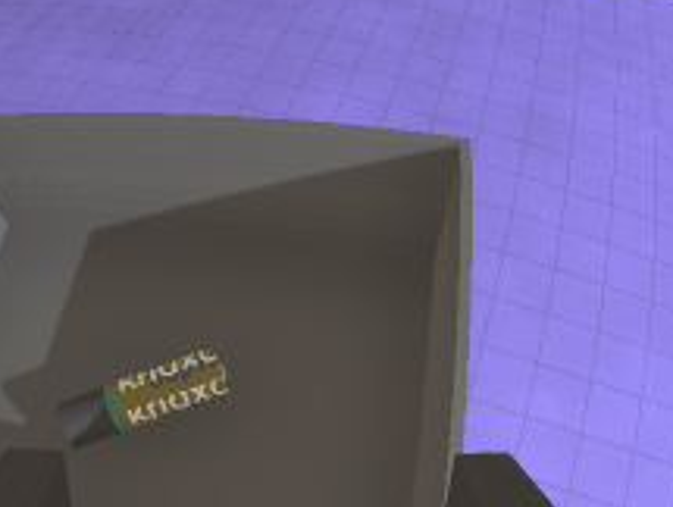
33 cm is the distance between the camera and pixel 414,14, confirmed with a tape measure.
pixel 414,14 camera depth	33 cm
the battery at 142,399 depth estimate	19 cm
